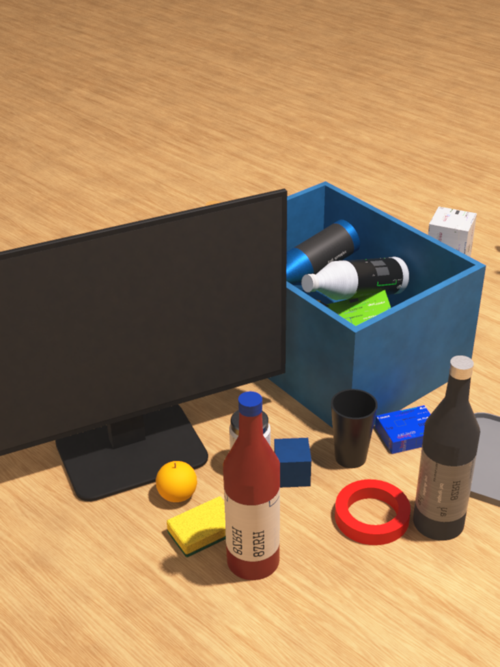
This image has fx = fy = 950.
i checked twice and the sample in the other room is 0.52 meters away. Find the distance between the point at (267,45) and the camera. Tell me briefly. In camera coordinates, the point at (267,45) has a depth of 3.11 meters.
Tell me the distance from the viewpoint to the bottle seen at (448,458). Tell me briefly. The depth of the bottle seen at (448,458) is 1.3 meters.
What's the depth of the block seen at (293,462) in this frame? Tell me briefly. Along the camera's viewing axis, the block seen at (293,462) is 1.46 meters out.
